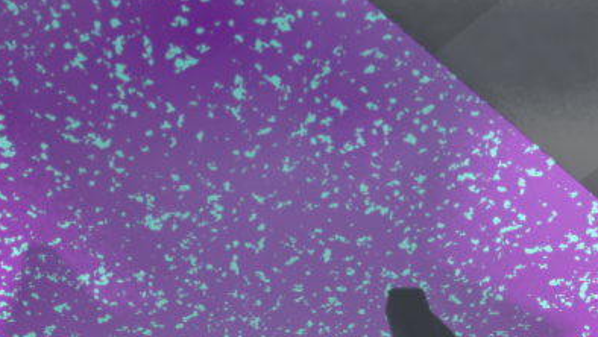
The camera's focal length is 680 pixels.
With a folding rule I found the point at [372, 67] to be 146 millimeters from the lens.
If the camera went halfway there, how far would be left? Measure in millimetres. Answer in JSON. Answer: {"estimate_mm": 73}
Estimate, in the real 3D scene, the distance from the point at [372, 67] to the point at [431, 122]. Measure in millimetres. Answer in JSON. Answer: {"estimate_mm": 20}
